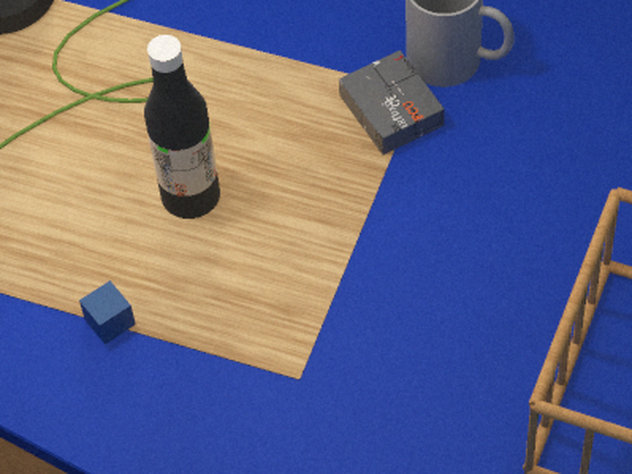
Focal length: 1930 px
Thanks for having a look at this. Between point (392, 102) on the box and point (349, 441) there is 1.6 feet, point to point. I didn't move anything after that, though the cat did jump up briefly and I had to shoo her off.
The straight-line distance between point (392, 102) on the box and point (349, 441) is 1.6 feet.
